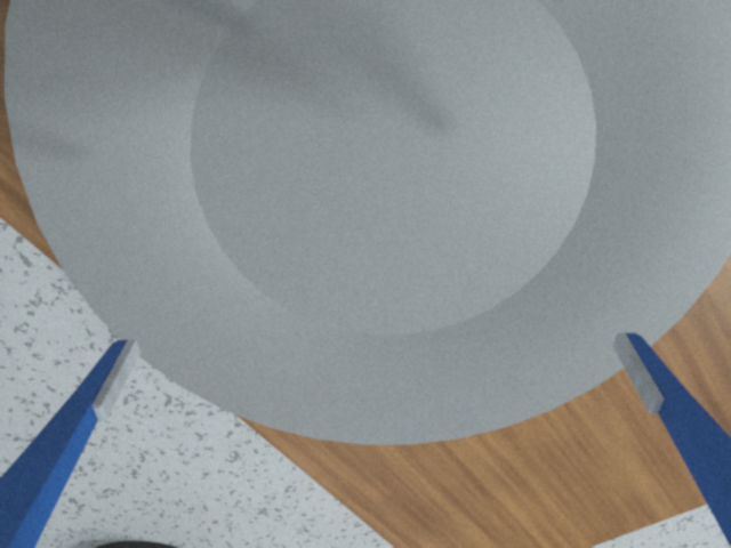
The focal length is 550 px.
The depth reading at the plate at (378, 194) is 18 cm.
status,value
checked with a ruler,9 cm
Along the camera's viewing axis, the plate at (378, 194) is 9 cm out.
